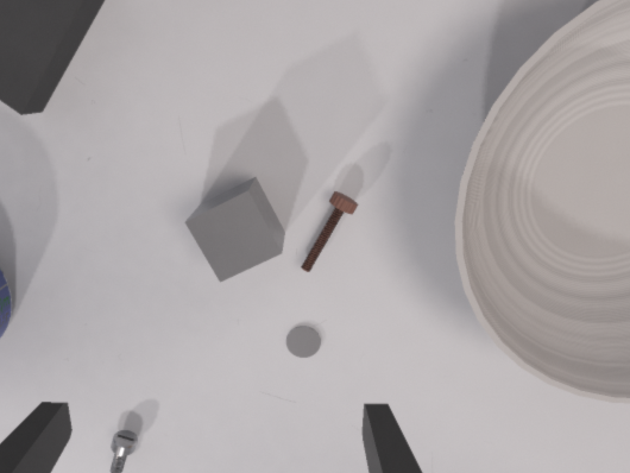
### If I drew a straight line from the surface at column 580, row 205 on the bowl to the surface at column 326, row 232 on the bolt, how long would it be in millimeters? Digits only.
133

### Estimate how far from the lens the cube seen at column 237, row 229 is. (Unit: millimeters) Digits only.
234

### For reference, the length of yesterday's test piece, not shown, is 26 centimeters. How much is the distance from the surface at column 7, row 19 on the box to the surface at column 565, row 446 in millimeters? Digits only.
386

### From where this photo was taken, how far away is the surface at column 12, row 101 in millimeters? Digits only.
227

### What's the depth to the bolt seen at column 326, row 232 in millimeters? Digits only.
262

